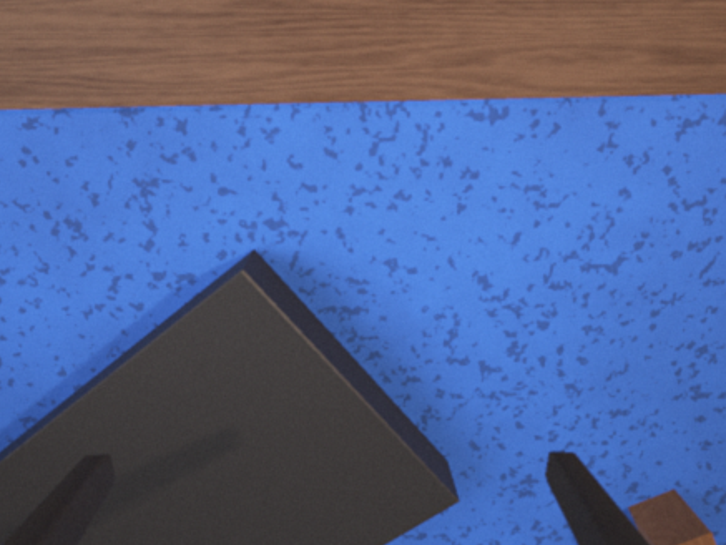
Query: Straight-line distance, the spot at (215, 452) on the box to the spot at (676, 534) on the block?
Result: 24 centimeters
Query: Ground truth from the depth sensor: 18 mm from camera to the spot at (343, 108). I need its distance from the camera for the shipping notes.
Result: That 18 mm doesn't fit this picture. I'd estimate 18 centimeters.
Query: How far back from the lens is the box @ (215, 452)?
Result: 21 centimeters
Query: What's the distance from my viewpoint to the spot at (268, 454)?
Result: 21 centimeters
